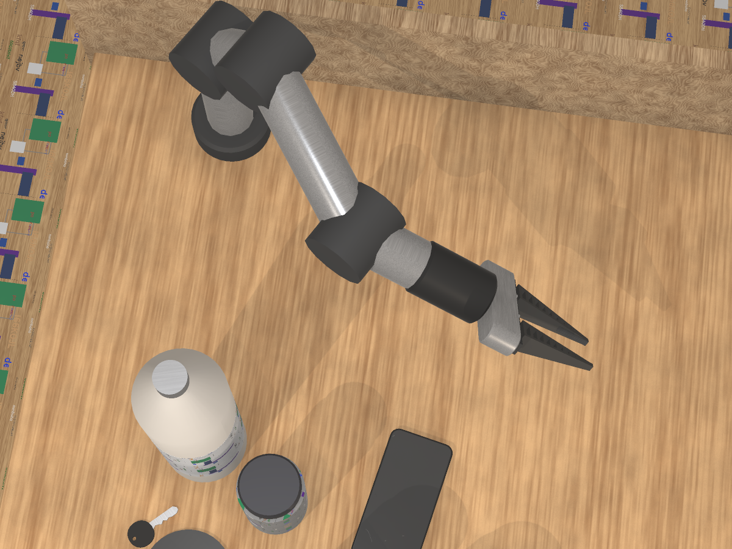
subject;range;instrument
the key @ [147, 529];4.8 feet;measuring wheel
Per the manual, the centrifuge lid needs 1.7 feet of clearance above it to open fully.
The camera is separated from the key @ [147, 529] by 4.8 feet.
